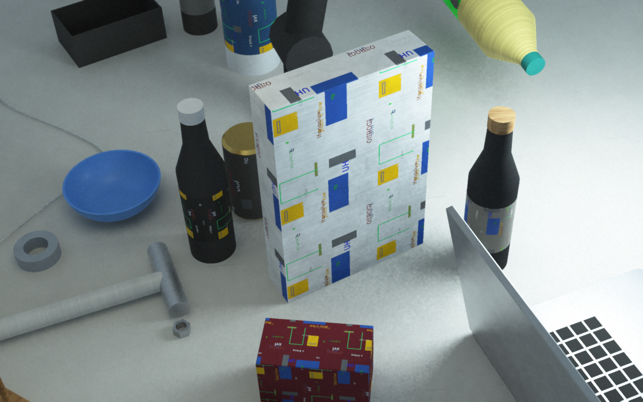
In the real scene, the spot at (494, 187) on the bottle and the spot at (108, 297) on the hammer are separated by 481 mm, point to point.
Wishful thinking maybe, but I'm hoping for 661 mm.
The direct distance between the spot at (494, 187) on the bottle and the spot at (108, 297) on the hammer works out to 481 mm.
